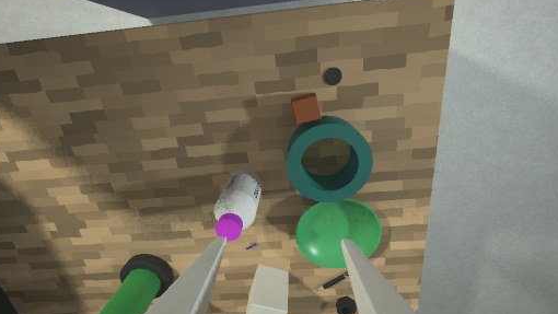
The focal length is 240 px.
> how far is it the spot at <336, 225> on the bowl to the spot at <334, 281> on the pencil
11.8 cm
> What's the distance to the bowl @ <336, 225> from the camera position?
40.2 cm
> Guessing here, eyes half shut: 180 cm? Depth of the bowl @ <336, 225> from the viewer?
40.2 cm
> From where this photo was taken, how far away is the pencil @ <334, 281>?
44.2 cm
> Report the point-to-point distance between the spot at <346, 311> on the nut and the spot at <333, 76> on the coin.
42.9 cm
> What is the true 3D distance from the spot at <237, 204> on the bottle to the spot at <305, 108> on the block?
14.5 cm
